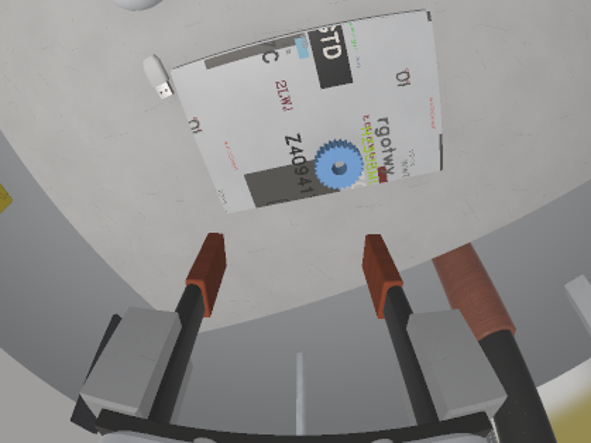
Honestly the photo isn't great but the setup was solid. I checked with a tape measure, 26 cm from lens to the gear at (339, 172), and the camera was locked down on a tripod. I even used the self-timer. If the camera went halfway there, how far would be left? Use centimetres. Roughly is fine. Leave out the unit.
13
